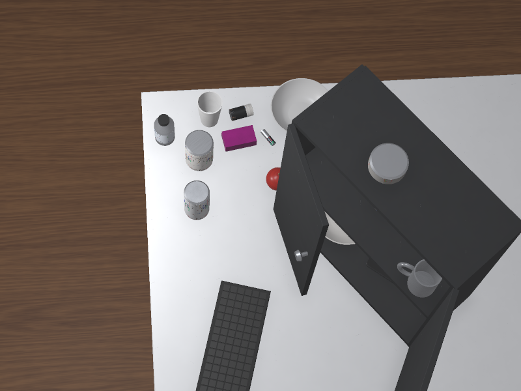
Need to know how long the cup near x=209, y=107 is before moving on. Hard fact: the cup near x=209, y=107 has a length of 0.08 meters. 0.08 meters
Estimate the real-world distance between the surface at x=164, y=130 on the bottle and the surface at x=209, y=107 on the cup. 0.13 meters
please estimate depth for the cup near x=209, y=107 2.42 meters
